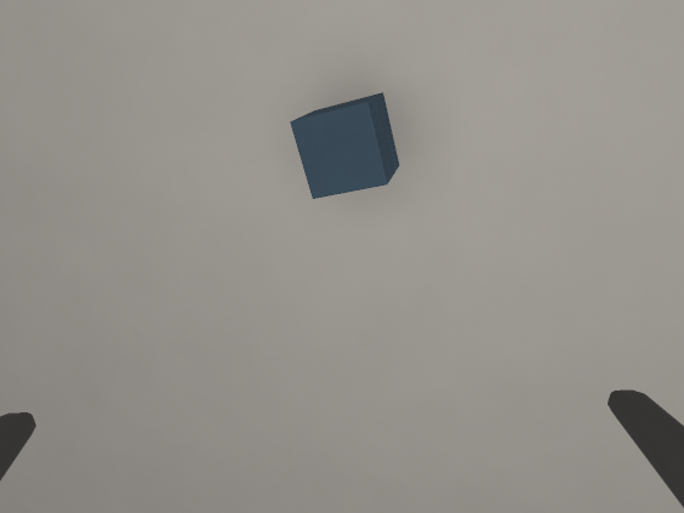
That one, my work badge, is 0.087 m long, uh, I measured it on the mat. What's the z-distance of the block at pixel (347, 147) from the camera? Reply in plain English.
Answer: I'd estimate 0.232 m.
